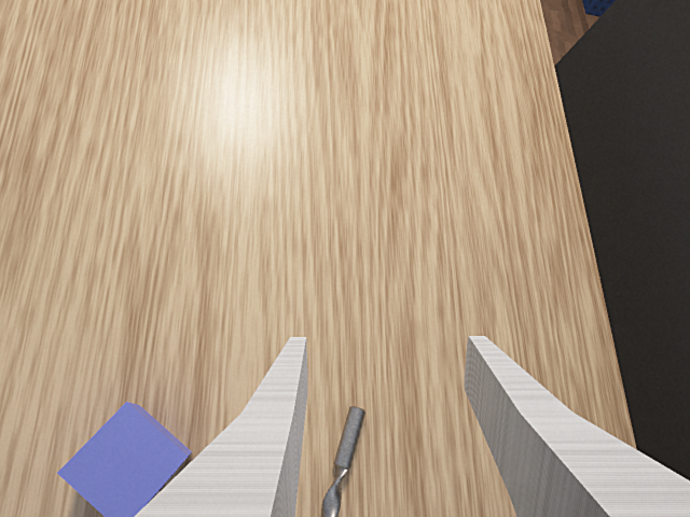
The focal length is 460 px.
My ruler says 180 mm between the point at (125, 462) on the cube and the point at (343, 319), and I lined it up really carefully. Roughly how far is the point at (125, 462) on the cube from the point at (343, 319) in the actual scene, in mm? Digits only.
180
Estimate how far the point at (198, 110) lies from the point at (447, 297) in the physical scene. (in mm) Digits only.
273
